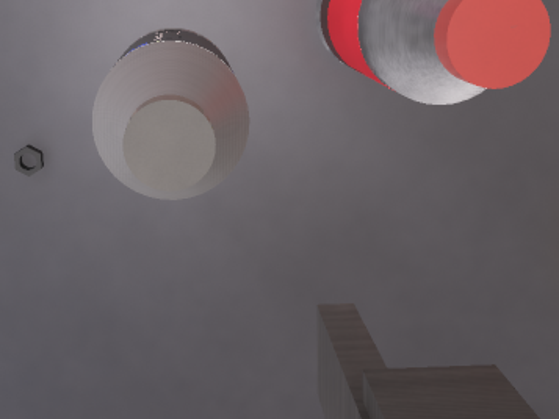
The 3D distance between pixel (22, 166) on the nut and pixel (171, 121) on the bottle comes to 16.7 centimeters.
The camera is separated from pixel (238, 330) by 45.6 centimeters.
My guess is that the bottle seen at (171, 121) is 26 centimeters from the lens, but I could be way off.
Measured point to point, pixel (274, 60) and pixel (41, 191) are 13.2 centimeters apart.
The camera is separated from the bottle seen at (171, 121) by 27.6 centimeters.
